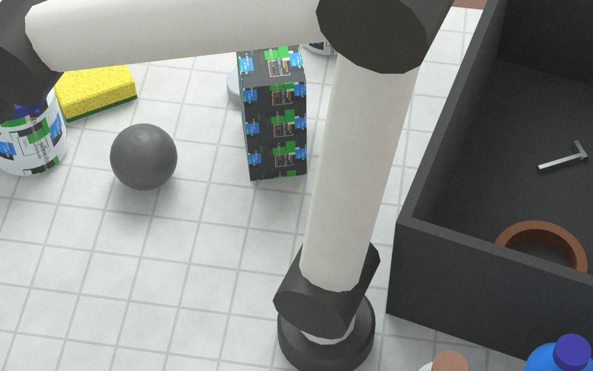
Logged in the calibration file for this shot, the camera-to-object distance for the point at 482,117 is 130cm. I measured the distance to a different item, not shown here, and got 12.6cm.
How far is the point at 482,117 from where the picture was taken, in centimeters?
Measured from the camera, the point at 482,117 is 130cm away.
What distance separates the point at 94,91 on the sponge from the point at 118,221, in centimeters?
The point at 94,91 on the sponge and the point at 118,221 are 16.7cm apart.
